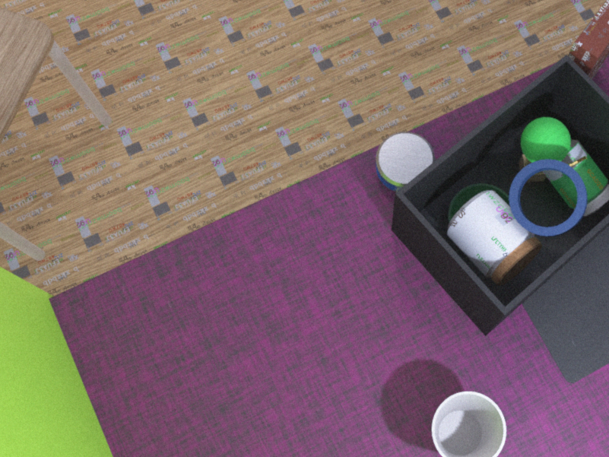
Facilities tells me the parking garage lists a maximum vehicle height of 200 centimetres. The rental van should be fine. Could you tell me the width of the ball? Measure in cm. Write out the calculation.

Distance from the camera ≈ 111.5 cm
Edge pixels: (520, 140), (569, 138)
Apparent size = sqrt((569 - 520)^2 + (140 - 138)^2) = 49 px
Focal length ≈ 840 px
Actual size = distance from the camera * apparent size / focal length = 111.5 * 49 / 840 = 6.5 cm
